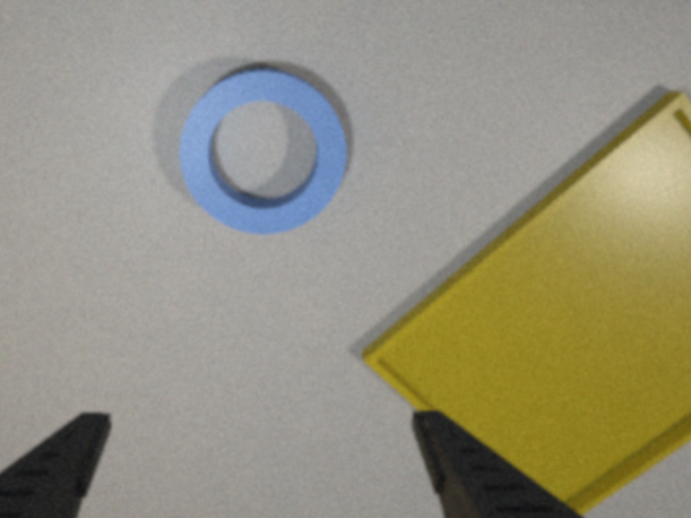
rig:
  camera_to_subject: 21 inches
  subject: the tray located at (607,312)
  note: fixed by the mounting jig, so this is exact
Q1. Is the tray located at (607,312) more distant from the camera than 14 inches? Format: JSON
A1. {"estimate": true}

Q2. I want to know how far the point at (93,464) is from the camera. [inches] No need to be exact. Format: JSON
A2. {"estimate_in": 5}

